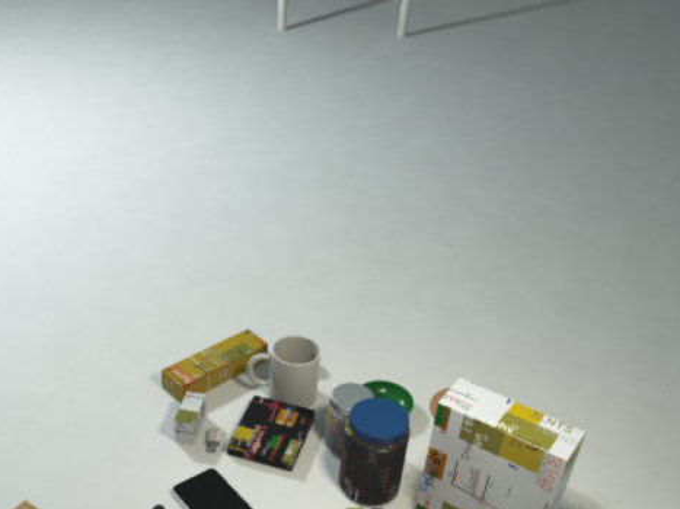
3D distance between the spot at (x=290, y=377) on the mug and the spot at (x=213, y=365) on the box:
14 centimetres
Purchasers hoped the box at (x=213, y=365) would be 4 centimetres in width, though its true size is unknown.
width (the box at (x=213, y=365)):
6 centimetres
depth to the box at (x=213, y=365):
140 centimetres
